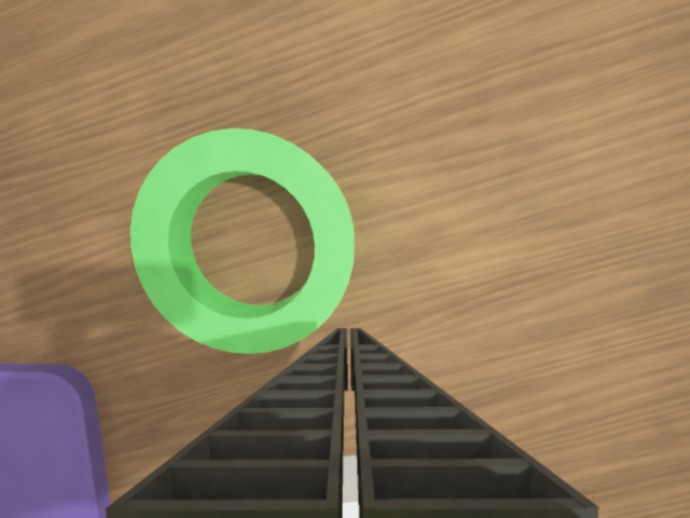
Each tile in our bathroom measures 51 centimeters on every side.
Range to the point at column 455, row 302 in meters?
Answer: 0.199
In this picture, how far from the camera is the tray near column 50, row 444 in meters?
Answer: 0.223
